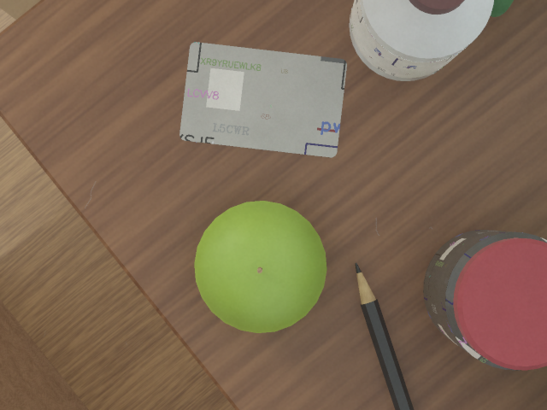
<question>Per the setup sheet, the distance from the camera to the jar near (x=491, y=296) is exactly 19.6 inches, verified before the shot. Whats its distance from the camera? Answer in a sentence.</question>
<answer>The depth is 19.6 inches.</answer>
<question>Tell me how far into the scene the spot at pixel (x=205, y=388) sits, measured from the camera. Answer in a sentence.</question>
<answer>The camera is 58 inches from the spot at pixel (x=205, y=388).</answer>
